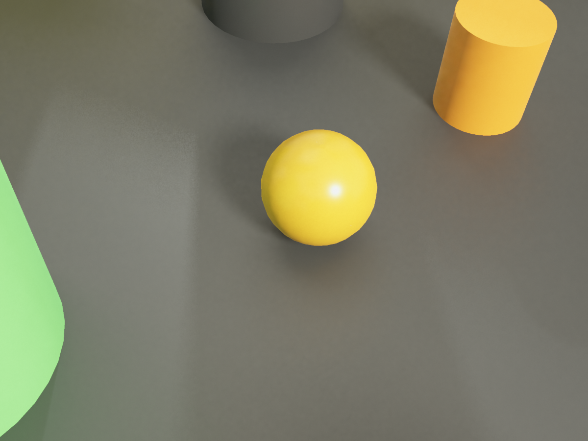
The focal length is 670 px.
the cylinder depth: 27.3 cm.
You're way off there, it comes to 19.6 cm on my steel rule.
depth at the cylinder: 19.6 cm.
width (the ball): 3 cm.
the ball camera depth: 16.4 cm.
